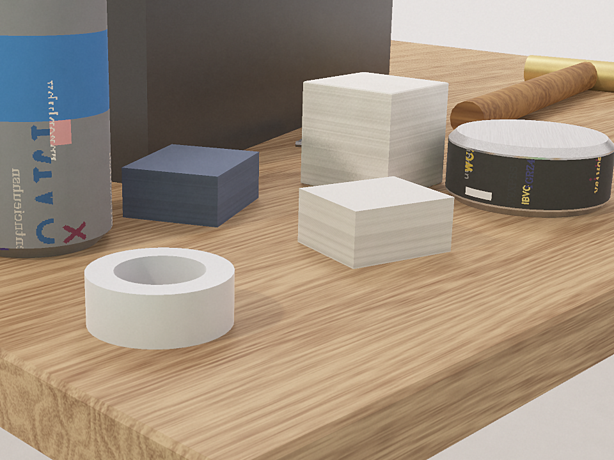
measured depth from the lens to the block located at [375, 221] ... 426 millimeters
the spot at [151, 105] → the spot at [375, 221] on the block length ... 170 millimeters
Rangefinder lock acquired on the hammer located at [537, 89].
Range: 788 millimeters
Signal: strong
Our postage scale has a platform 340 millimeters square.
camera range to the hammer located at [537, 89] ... 788 millimeters
